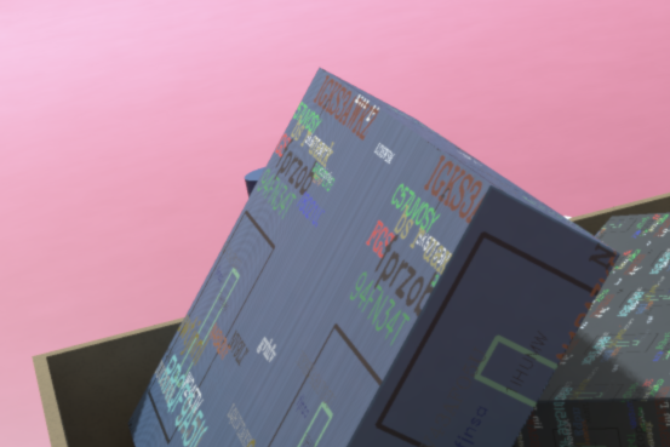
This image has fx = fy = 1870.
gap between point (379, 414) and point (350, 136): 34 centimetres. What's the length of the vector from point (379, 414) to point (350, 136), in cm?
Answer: 34 centimetres
